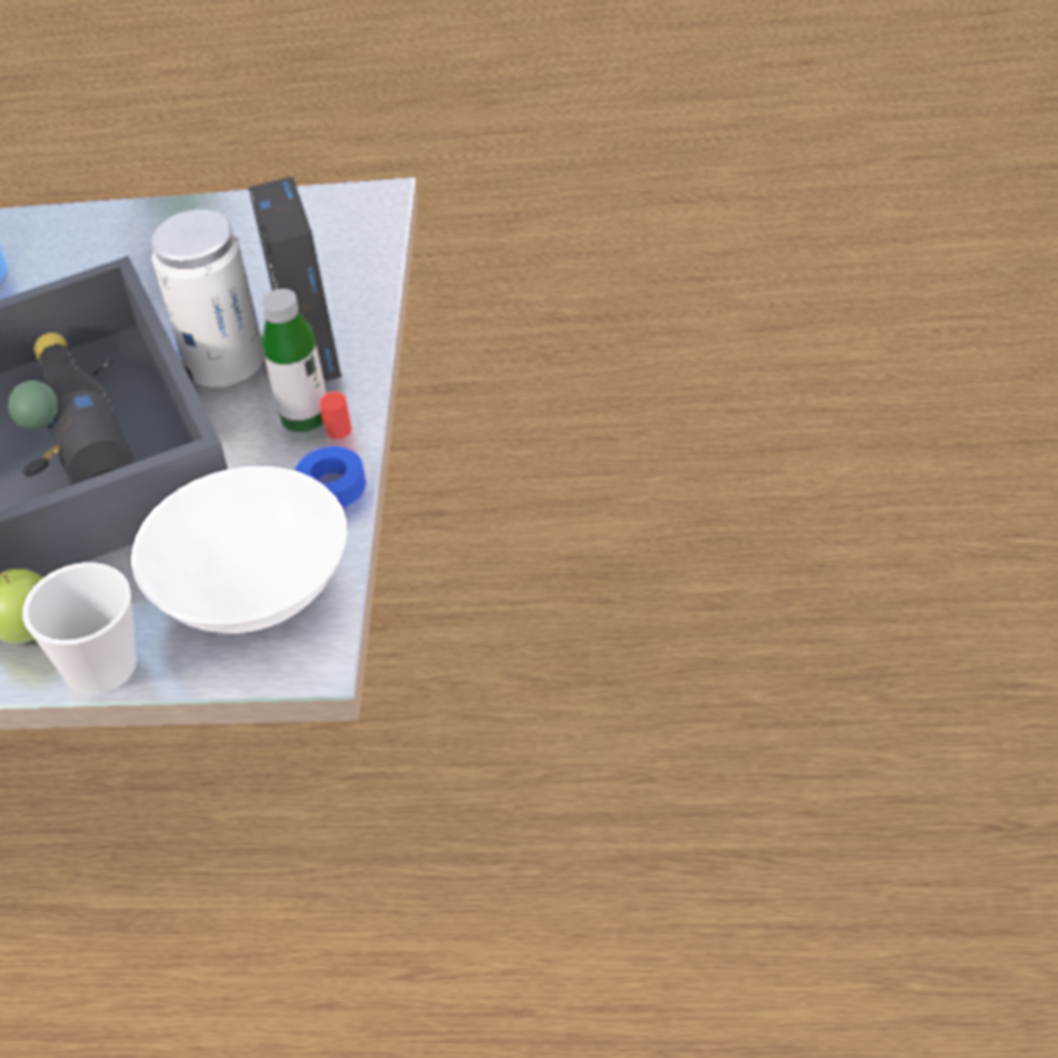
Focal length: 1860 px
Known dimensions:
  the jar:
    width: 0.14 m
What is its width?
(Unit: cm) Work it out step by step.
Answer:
Actual size = 14.0 cm (from the question)
There's nothing to calculate: the width is 14.0 cm.
